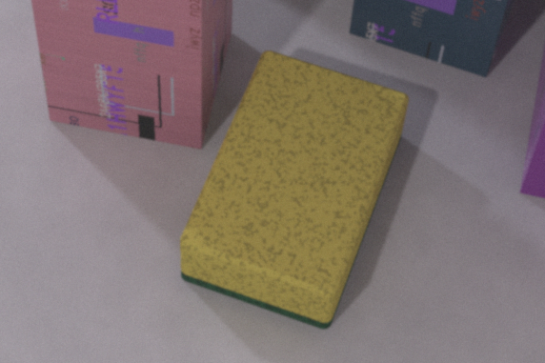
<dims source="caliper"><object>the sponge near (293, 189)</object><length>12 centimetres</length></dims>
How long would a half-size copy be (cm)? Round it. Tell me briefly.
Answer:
Going by the figure you gave, it's 6 centimetres.
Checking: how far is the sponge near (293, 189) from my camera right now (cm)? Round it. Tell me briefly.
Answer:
The camera is separated from the sponge near (293, 189) by 73 centimetres.
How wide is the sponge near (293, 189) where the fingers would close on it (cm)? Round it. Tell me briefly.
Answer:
The sponge near (293, 189) has a width of 8 centimetres.
